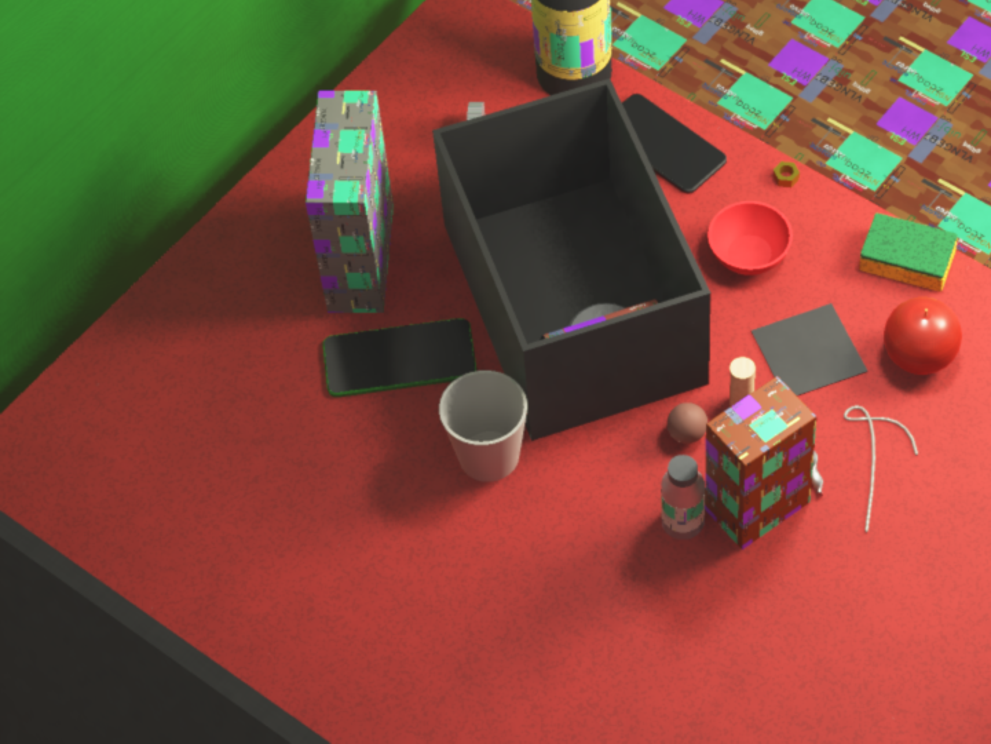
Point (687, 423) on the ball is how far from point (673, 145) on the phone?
Roughly 39 cm
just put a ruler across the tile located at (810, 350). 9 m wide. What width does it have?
That 9 m doesn't fit this picture. I'd estimate 9 cm.
